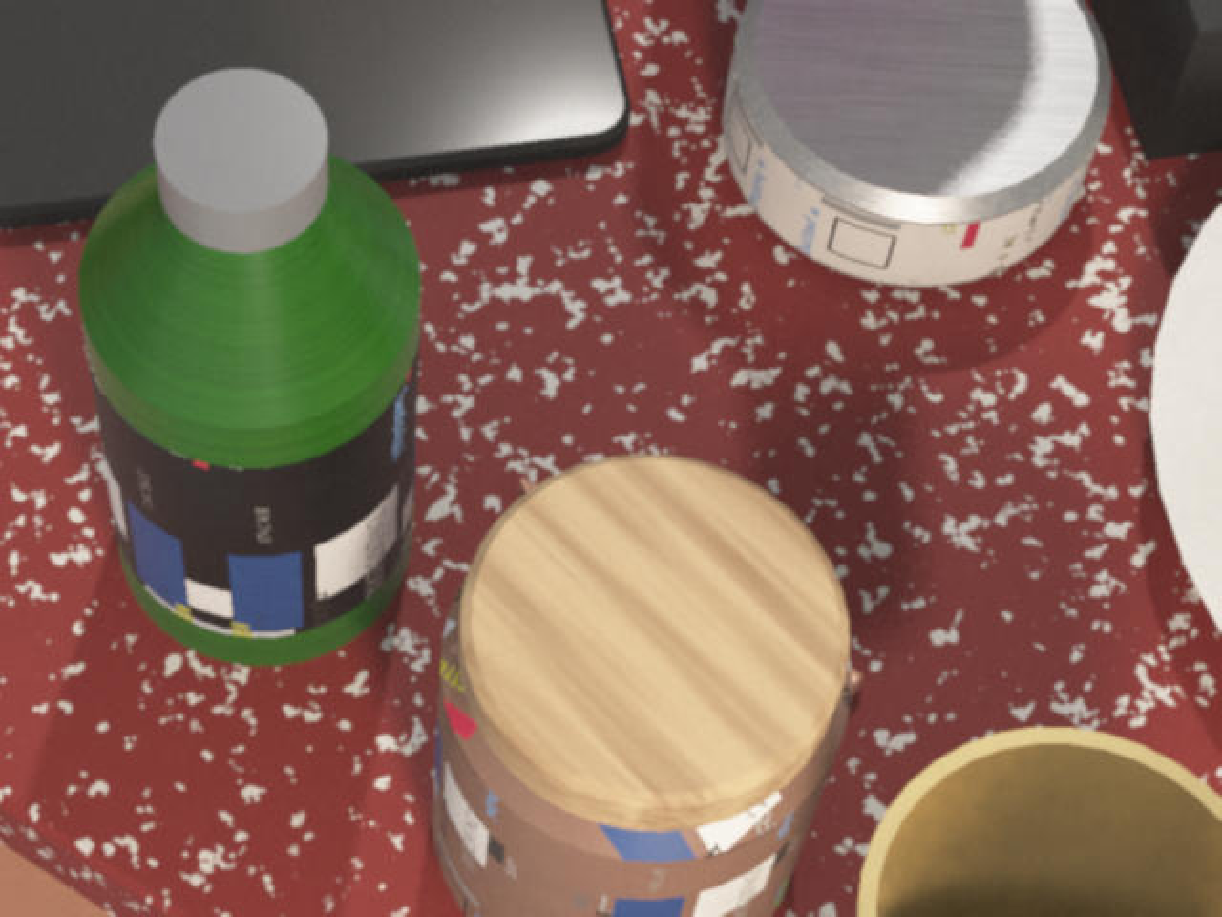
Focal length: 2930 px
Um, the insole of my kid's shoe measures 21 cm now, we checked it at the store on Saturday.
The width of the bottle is 6 cm.
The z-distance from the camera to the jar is 51 cm.
